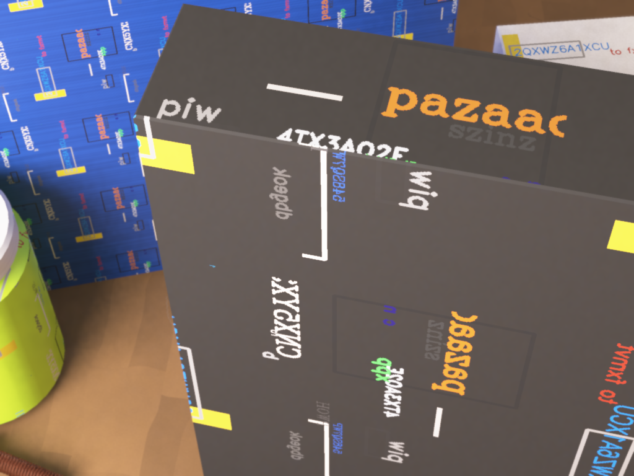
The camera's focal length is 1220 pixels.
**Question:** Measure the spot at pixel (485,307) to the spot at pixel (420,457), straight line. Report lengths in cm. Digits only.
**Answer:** 12.1

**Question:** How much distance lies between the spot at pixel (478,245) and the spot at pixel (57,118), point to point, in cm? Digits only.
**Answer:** 24.7

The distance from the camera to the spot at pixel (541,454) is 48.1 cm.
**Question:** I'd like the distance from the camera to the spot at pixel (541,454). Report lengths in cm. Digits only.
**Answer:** 48.1

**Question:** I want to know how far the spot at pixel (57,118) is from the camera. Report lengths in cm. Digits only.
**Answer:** 55.4

